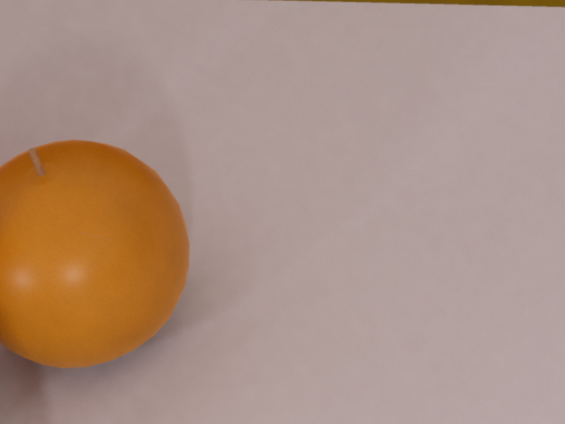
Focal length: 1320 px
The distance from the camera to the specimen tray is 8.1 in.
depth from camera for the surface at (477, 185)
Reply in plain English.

Around 19.3 in.

